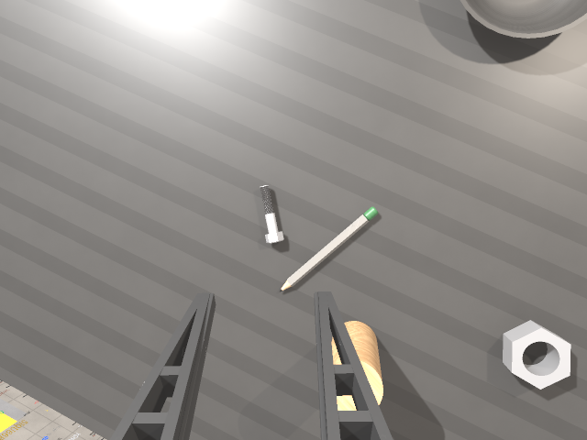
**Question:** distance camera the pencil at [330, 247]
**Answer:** 13.4 in

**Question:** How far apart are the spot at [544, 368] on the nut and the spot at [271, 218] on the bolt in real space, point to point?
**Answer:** 9 in

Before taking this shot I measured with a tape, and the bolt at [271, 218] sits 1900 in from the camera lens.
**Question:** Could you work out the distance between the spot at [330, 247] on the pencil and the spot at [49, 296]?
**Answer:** 9.9 in

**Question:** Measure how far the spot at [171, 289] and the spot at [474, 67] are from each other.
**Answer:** 11.7 in

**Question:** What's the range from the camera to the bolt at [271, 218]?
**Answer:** About 13.5 in, going by the photo. Is 1900 in a typo?

